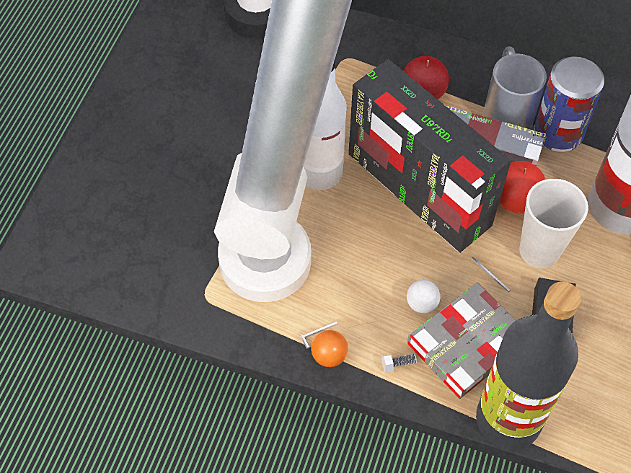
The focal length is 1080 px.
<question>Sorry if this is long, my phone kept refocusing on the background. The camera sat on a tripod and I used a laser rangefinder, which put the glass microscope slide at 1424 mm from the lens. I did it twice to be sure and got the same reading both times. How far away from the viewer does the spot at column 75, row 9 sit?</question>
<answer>Around 2408 mm.</answer>
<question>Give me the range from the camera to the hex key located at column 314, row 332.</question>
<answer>Around 1272 mm.</answer>
